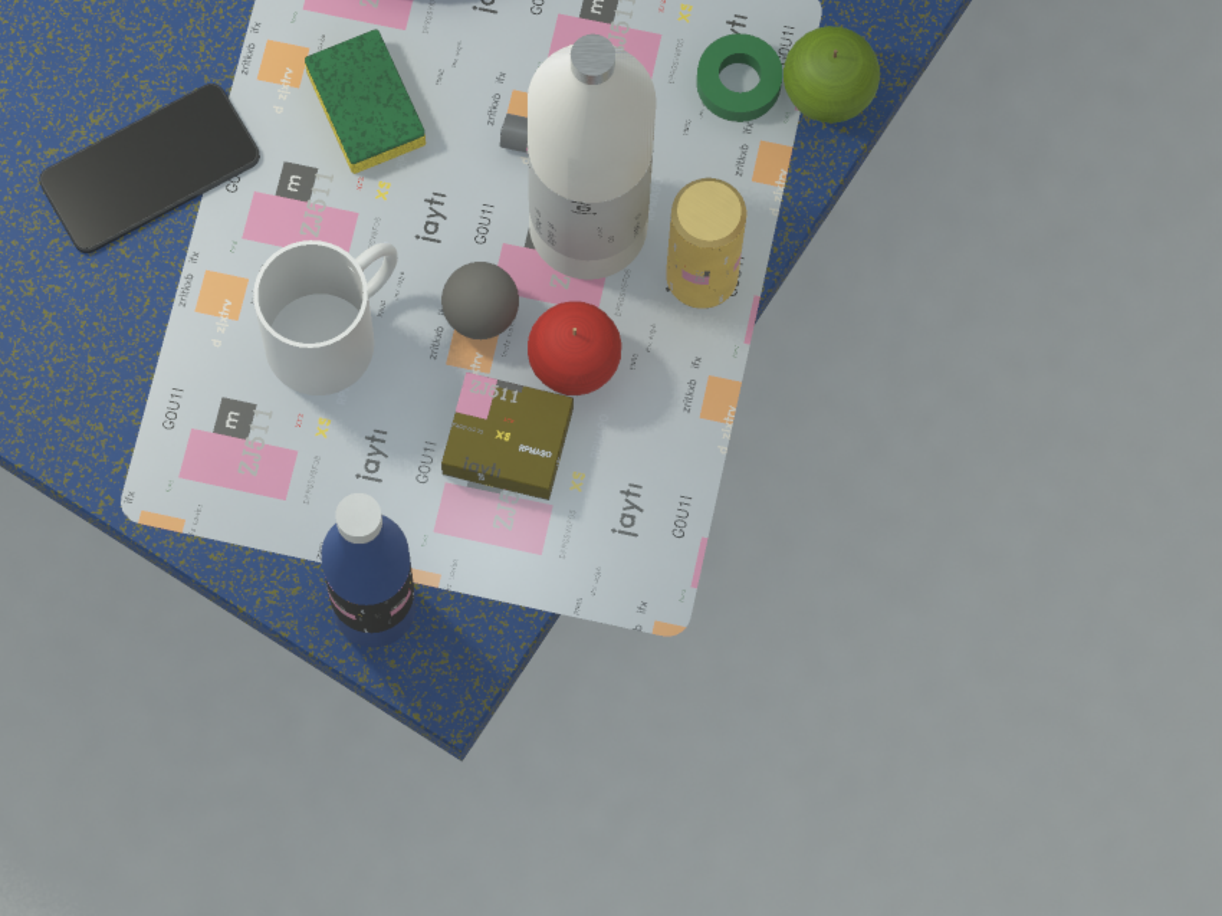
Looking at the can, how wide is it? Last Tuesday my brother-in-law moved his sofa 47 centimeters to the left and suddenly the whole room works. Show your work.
Depth ≈ 261.2 cm
Edge pixels: (668, 240), (741, 246)
Apparent size = √((741 - 668)² + (246 - 240)²) = 73 px
Focal length ≈ 3700 px
True size = depth × apparent size / focal length = 261.2 × 73 / 3700 = 5.2 cm
